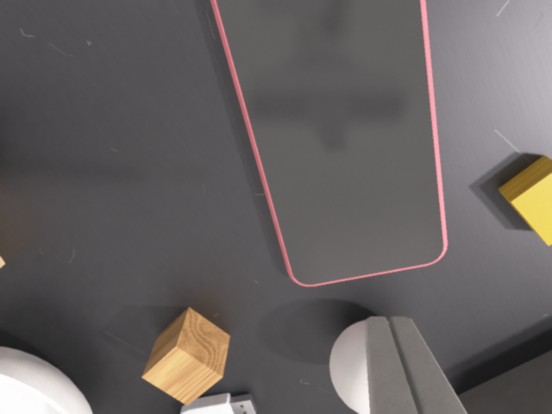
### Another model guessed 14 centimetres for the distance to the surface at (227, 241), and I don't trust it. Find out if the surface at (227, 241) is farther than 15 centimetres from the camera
Yes.

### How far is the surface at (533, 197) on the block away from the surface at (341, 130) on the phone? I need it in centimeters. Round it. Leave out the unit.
8

